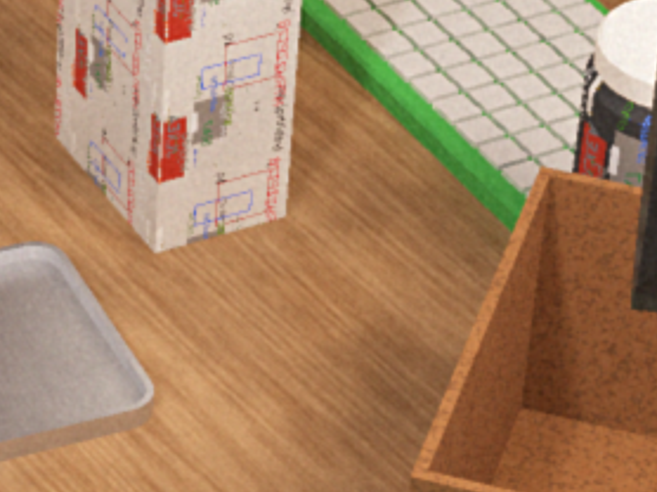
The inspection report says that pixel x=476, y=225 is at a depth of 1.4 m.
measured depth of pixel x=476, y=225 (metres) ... 1.4
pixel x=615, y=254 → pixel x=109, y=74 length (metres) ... 0.2
